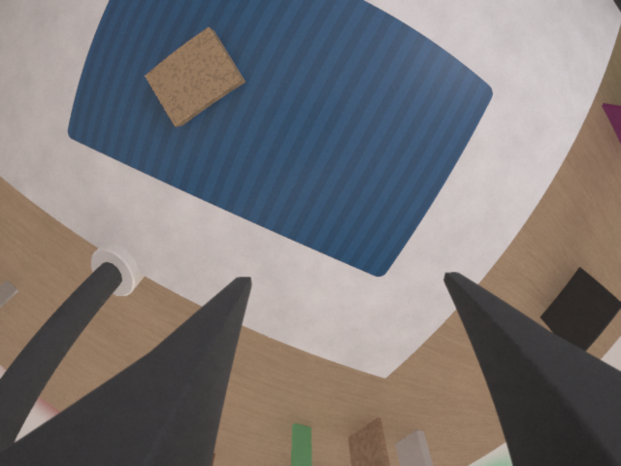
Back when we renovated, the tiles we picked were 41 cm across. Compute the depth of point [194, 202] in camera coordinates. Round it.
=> About 36 cm
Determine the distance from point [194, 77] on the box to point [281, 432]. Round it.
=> About 265 cm
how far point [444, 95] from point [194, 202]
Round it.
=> About 35 cm
